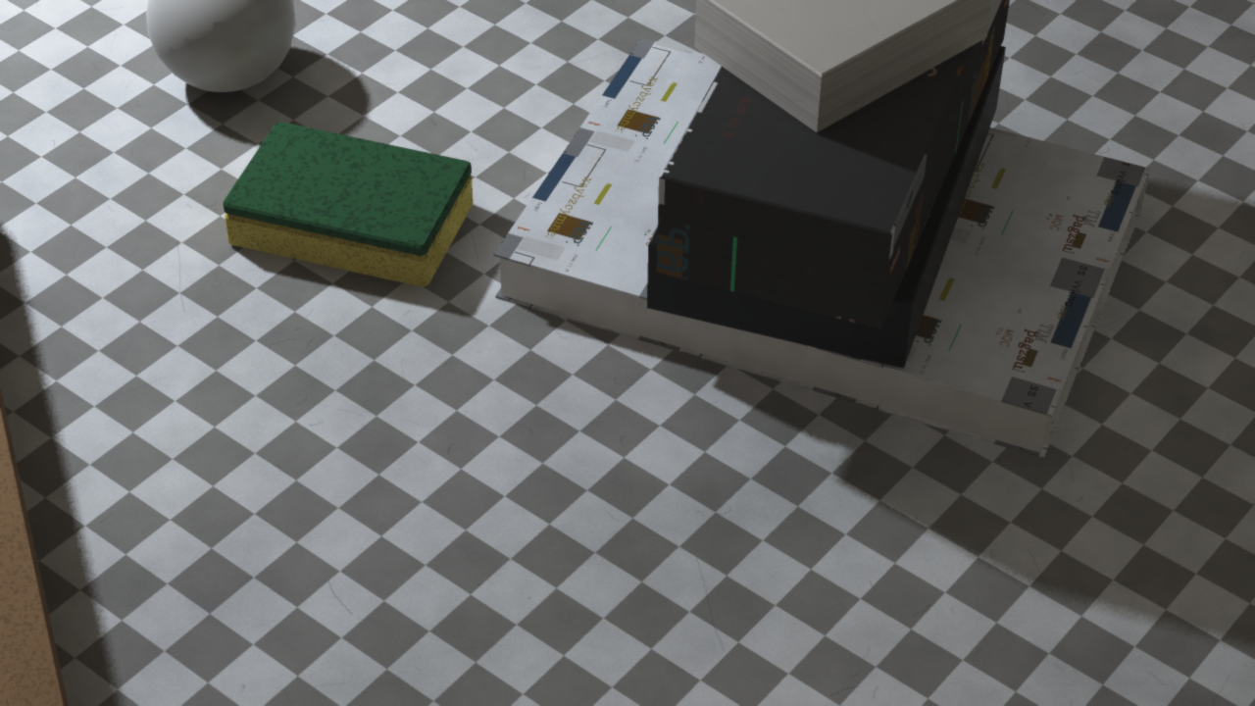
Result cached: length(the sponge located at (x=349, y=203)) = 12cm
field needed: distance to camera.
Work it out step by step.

Physical span = 12.0 cm, as given
Endpoints: (239, 178), (459, 227)
Span in pixels = √((459 - 239)² + (227 - 178)²) = 225 px
Focal length ≈ 2380 px
Depth = focal length · physical span / span in pixels = 2380 · 12.0 / 225 = 126.9 cm
